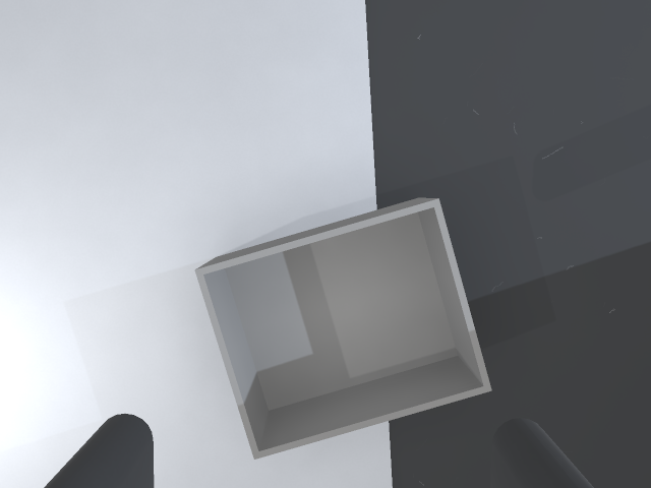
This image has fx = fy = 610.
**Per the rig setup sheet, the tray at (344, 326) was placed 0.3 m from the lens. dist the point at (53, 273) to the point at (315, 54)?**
0.167 m.

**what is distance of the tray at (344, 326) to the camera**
0.3 m.

